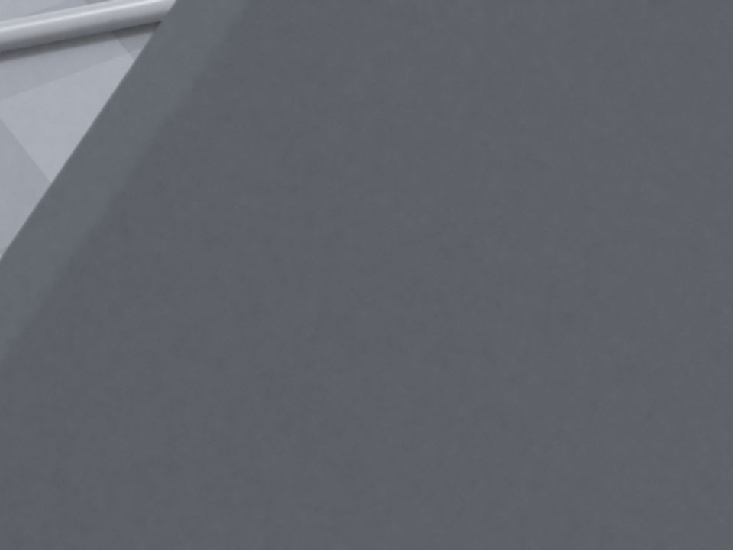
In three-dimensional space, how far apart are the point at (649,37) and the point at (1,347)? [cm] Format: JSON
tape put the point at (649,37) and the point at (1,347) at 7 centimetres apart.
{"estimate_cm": 7}
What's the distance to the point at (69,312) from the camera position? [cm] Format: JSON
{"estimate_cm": 24.8}
